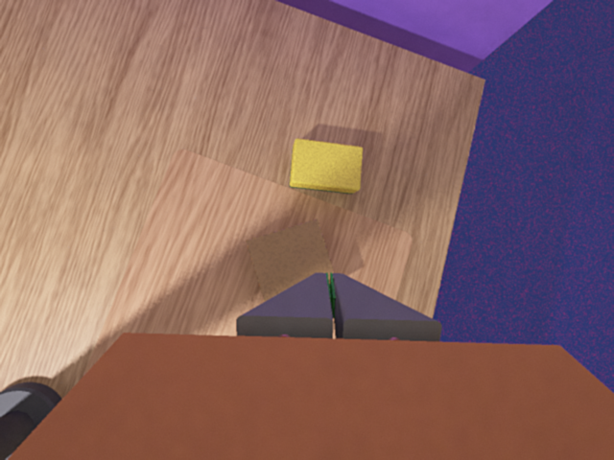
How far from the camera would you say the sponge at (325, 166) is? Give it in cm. About 46 cm
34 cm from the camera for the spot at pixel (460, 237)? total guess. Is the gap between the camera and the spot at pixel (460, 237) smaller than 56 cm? No
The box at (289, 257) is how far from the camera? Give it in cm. About 44 cm
